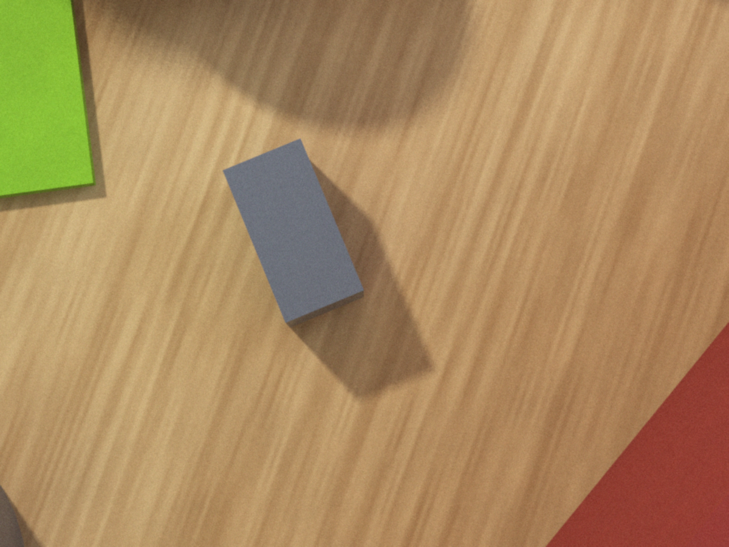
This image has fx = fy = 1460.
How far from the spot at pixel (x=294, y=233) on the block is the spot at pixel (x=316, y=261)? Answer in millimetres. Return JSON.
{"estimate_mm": 9}
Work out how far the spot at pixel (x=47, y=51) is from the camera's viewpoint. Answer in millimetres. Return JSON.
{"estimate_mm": 384}
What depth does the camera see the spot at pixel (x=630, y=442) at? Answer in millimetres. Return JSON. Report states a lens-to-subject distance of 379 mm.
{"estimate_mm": 379}
